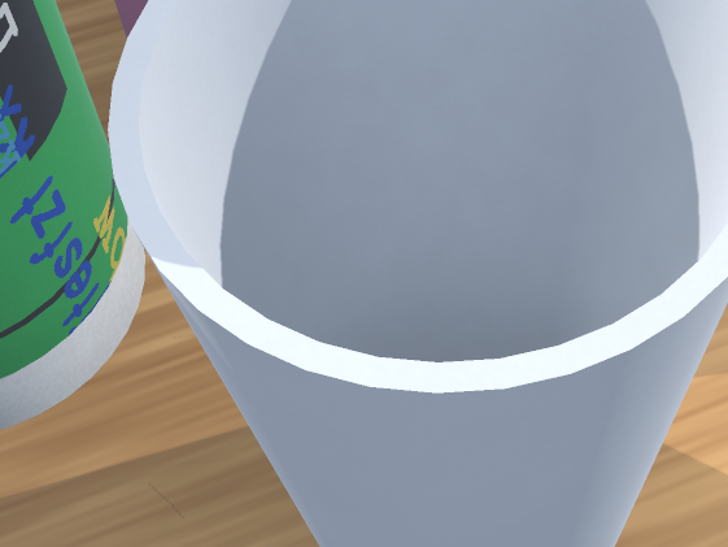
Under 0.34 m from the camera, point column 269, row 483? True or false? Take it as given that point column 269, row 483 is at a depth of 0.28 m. True
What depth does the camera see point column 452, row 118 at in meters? 0.23
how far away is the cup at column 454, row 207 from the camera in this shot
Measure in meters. 0.24
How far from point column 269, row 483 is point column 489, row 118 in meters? 0.09
